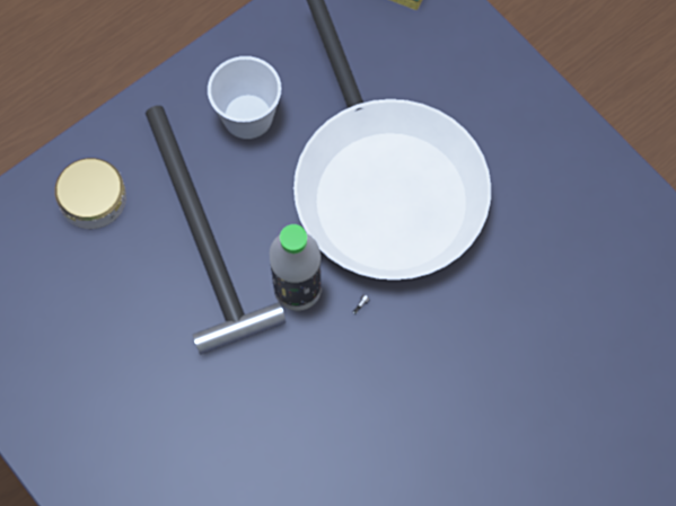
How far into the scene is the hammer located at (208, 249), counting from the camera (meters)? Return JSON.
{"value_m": 1.74}
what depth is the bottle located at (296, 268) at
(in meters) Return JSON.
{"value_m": 1.63}
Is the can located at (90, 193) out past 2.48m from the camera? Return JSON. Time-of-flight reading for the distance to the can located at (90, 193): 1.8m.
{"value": false}
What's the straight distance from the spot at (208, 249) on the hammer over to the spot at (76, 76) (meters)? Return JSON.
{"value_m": 0.93}
